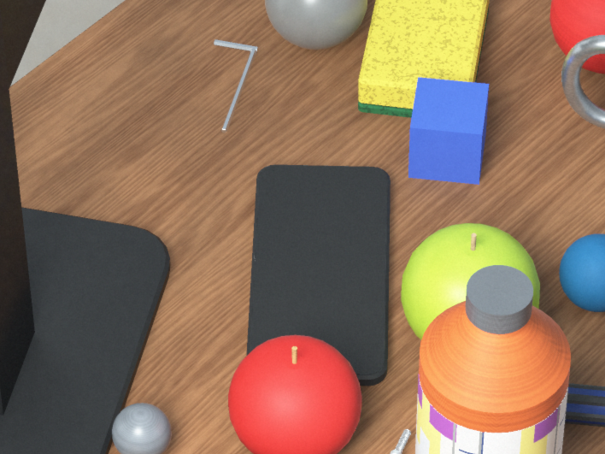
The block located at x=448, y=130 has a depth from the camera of 1.53 meters.
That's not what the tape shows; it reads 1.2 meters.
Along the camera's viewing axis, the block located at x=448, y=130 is 1.2 meters out.
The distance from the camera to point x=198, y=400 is 1.14 meters.
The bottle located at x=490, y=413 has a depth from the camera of 1.04 meters.
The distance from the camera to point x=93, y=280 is 1.17 meters.
